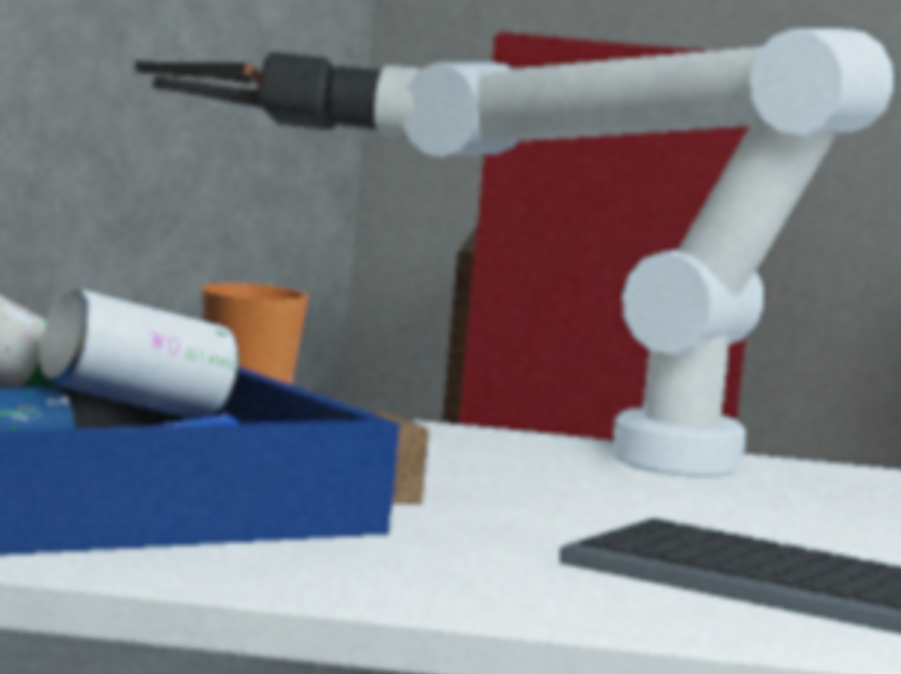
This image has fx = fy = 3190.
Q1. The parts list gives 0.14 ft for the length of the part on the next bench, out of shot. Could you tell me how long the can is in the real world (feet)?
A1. 0.4

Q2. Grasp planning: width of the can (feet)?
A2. 0.2

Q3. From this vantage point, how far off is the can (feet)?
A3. 7

